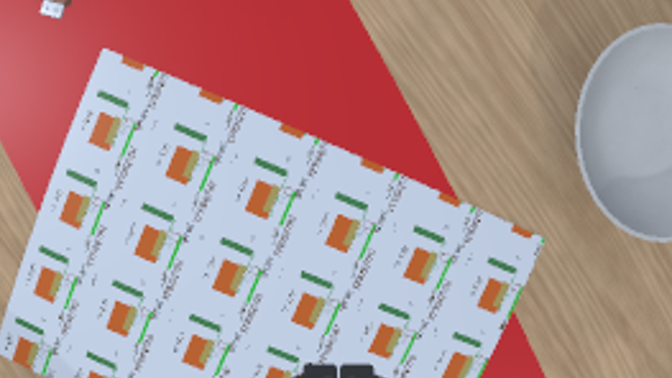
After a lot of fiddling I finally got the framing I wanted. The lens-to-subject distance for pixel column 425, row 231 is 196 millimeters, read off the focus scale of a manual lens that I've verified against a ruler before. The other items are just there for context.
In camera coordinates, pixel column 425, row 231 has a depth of 196 millimeters.
